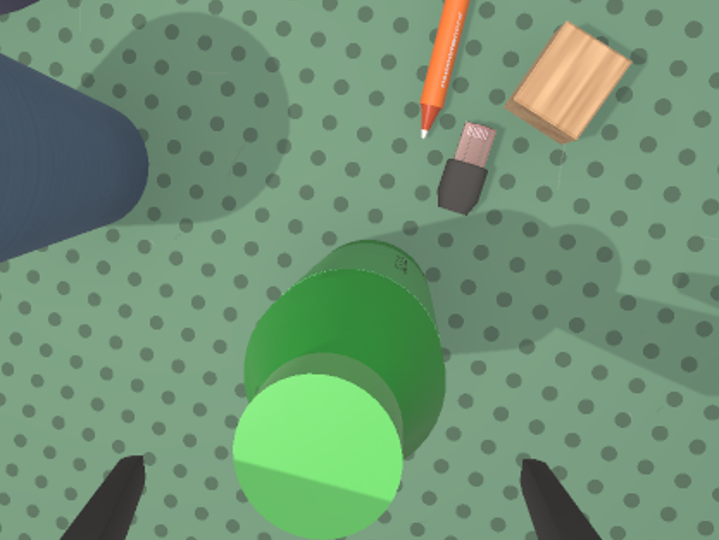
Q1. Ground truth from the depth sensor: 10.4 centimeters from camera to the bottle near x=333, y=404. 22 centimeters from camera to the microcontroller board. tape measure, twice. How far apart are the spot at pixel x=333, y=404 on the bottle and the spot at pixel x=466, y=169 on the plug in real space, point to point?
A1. 14.1 centimeters

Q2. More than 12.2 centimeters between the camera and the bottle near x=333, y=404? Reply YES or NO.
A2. NO

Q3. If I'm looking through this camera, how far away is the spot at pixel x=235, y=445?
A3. 10.7 centimeters

